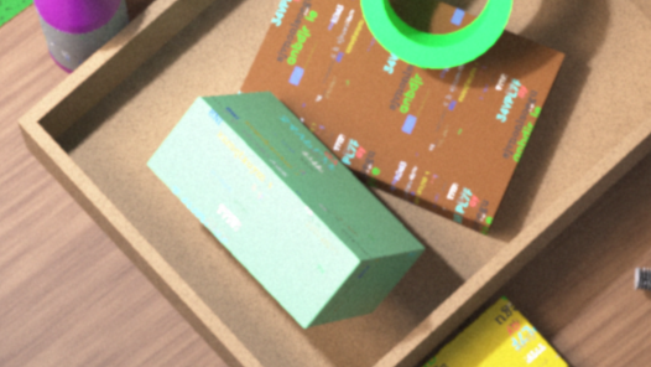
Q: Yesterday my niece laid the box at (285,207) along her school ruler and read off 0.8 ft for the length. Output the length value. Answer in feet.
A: The span of the box at (285,207) along its longest direction is 0.8 ft.
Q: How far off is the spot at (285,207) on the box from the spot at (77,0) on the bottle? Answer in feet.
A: Measured point to point, the spot at (77,0) on the bottle and the spot at (285,207) on the box are 0.8 ft apart.
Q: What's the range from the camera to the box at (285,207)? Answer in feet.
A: The box at (285,207) has a depth from the camera of 9.1 ft.
